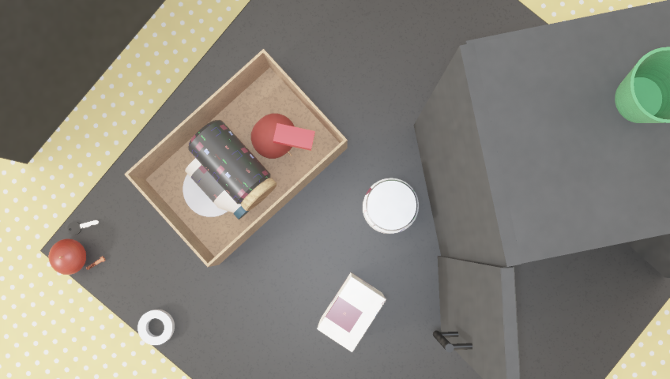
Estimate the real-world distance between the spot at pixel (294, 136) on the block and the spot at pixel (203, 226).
0.237 m
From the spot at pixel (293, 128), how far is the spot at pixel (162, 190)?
0.27 m
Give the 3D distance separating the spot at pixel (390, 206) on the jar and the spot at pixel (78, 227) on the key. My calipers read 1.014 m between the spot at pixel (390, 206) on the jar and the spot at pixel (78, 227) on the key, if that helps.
1.014 m
